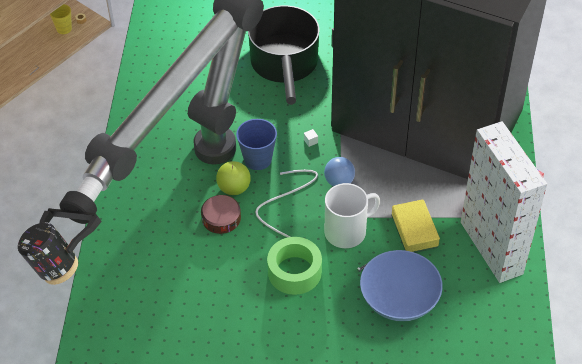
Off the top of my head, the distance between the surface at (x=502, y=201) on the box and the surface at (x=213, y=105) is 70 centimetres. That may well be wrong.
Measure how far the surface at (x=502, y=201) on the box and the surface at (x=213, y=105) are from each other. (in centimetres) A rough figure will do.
Approx. 66 centimetres
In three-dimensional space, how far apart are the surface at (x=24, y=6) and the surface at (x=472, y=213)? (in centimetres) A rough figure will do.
Approx. 177 centimetres
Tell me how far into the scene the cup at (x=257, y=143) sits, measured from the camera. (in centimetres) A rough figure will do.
Approx. 255 centimetres
